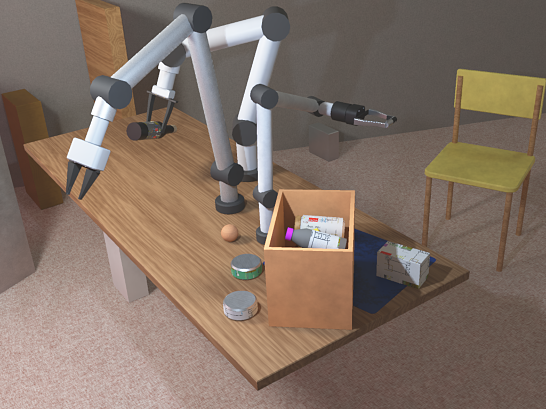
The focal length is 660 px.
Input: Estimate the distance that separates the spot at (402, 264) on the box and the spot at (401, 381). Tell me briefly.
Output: Roughly 1.04 m in a straight line.
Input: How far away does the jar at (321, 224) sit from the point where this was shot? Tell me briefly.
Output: 1.68 m or so.
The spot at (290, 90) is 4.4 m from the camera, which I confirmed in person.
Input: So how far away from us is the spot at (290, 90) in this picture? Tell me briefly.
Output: The stated value is 4.4 m.
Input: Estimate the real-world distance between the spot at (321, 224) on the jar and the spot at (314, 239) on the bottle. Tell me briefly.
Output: It comes to 0.15 m.
